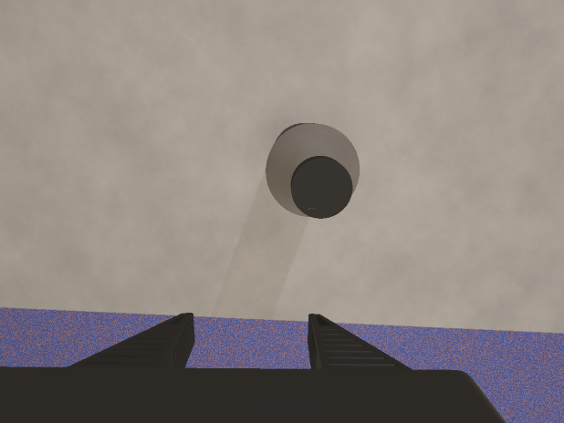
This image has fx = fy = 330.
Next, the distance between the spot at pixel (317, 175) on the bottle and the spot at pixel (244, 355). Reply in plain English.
121.5 centimeters or so.
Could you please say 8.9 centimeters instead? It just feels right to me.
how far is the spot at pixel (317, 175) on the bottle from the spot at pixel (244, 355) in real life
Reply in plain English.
About 121.5 centimeters.
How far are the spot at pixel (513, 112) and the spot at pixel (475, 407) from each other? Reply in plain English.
~36.7 centimeters
